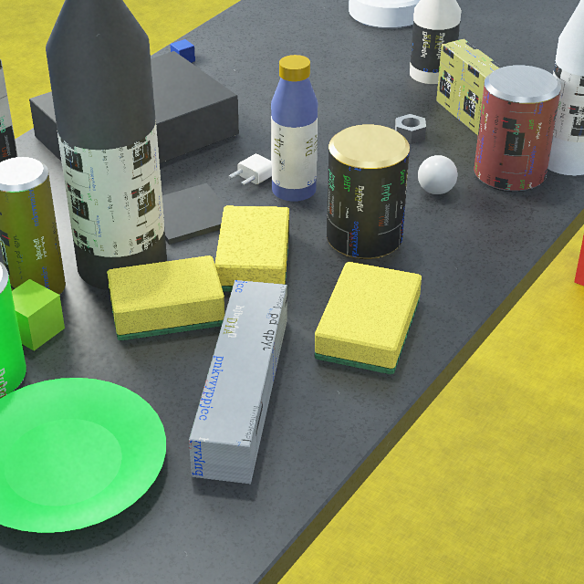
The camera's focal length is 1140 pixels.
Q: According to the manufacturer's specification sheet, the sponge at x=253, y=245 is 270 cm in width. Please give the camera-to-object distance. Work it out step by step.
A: 270 cm can't be right, so I'll go by the picture.
True size: about 6.6 cm
Edge pixels: (217, 249), (287, 249)
Size in the image = 287 - 217 = 70 px
Depth = focal length * true size / size in the image = 1140 * 6.6 / 70 = 107.5 cm
